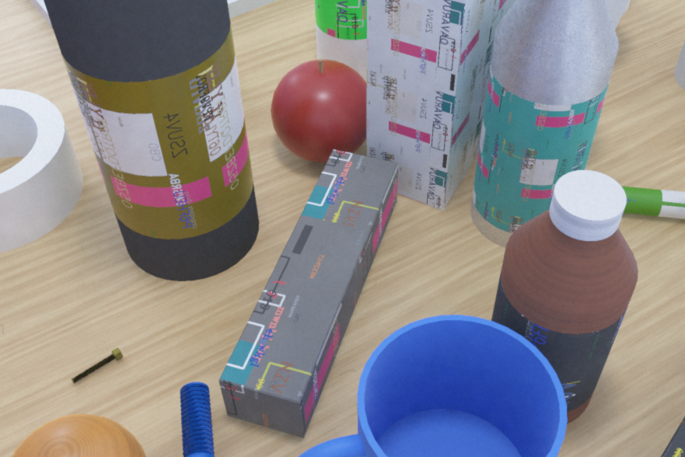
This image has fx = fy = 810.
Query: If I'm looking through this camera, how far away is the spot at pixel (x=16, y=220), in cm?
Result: 51.2 centimeters
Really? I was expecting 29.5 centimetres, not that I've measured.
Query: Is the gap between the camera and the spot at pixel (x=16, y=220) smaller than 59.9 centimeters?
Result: yes
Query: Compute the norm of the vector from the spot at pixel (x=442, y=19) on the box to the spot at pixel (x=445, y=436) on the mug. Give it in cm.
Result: 22.3 centimeters
